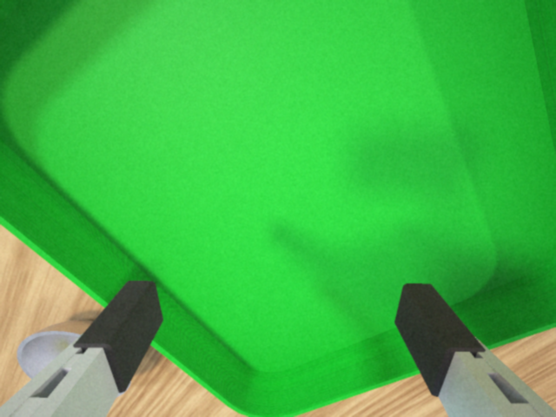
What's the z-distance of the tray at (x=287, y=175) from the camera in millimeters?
Close to 146 millimeters.
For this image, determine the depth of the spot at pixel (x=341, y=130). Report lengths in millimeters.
Depth: 136 millimeters.
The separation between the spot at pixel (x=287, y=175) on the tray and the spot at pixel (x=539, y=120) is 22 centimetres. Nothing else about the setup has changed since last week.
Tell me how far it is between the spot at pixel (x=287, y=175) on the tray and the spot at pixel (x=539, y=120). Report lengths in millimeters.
220 millimeters, as you mentioned.
